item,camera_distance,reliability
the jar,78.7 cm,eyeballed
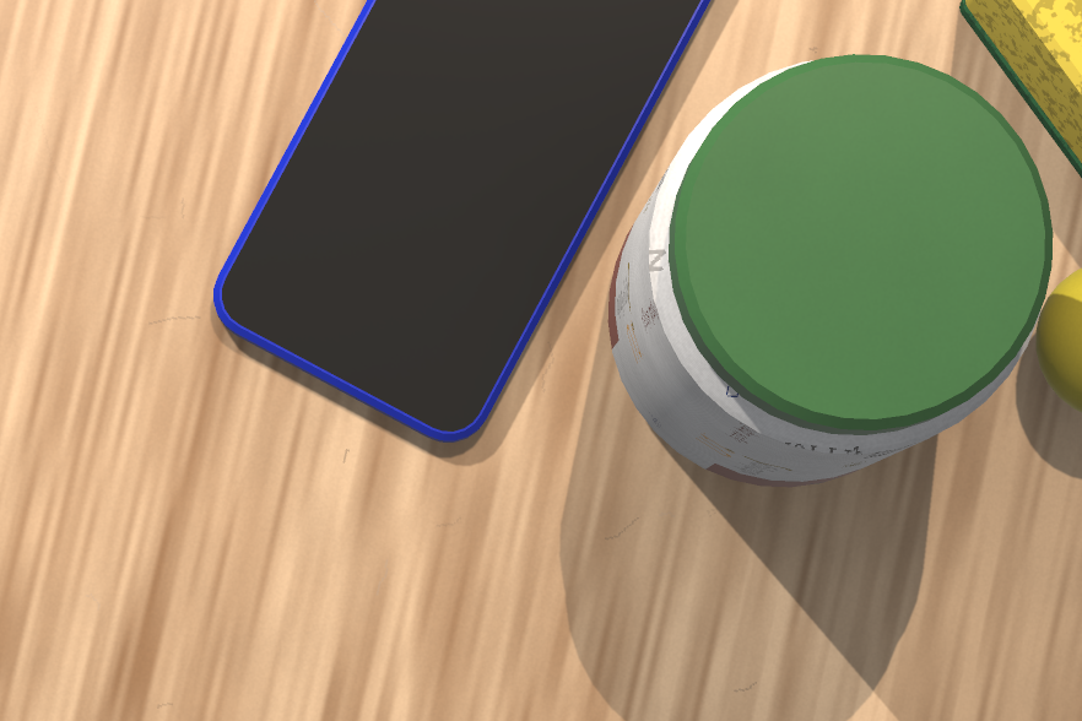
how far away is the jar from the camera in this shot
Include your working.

Real span ≈ 7.9 cm
Edge pixels: (666, 172), (1002, 381)
Apparent span = √((1002 - 666)² + (381 - 172)²) = 396 px
Focal length ≈ 3050 px
Distance from the camera = focal length × real span / apparent span = 3050 × 7.9 / 396 = 60.8 cm
